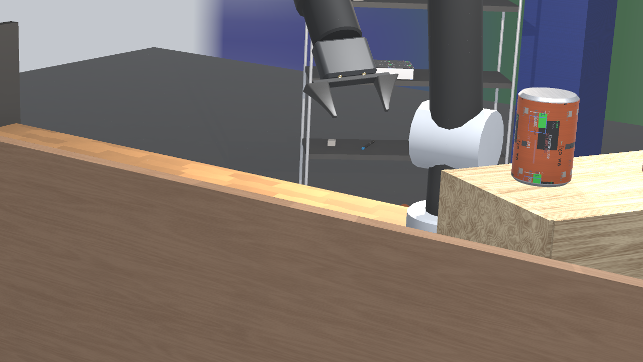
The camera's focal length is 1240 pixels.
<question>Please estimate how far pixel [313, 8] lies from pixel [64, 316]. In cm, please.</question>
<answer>52 cm</answer>
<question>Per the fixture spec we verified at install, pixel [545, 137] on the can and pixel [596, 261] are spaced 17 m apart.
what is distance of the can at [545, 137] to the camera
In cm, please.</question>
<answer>149 cm</answer>
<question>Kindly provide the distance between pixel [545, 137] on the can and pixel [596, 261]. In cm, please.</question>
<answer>It looks closer to 17 cm, so I'd double-check that 17 m.</answer>
